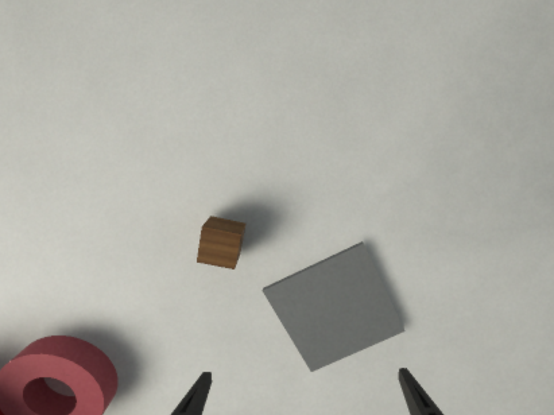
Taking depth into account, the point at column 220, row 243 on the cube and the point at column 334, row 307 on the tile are 8.5 cm apart.
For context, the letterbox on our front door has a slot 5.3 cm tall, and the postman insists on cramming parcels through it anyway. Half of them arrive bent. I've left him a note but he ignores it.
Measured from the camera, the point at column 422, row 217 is 21.1 cm away.
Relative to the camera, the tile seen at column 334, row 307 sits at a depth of 22.4 cm.
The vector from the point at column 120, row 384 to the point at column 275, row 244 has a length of 14.8 cm.
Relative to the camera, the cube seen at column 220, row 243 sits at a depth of 19.9 cm.
